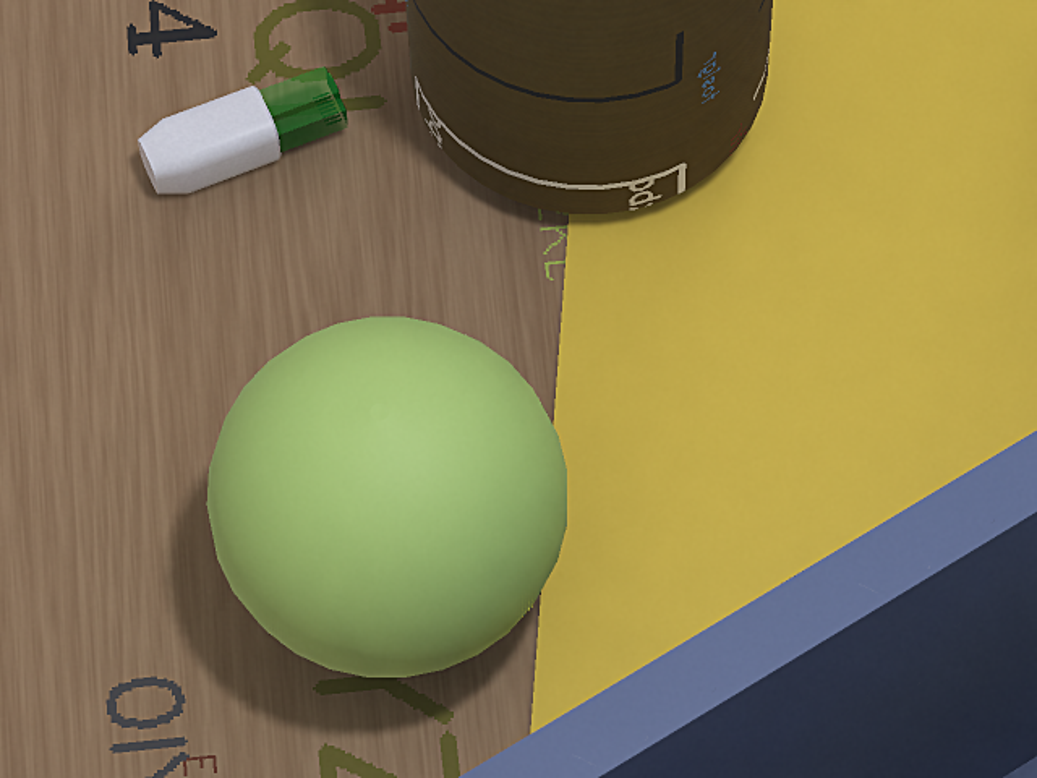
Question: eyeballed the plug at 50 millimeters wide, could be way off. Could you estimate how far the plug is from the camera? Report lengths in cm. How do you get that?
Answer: Actual size: about 1.6 cm
Endpoints: (229, 94), (256, 167)
Size in the image = sqrt((256 - 229)^2 + (167 - 94)^2) = 78 px
Focal length: about 3990 px
Distance from the camera = focal length * actual size / size in the image = 3990 * 1.6 / 78 = 81.8 cm
